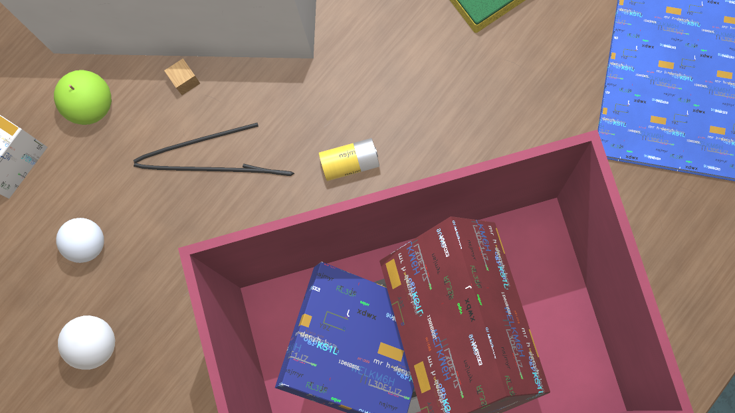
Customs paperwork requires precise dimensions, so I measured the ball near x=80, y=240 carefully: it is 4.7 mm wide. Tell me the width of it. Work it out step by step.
4.7 mm can't be right, so I'll go by the picture.
Depth ≈ 97.0 cm
Opposite edges: (63, 224), (95, 256)
Apparent span = √((95 - 63)² + (256 - 224)²) = 45 px
Focal length ≈ 910 px
Real span = depth · apparent span / focal length = 97.0 · 45 / 910 = 4.8 cm
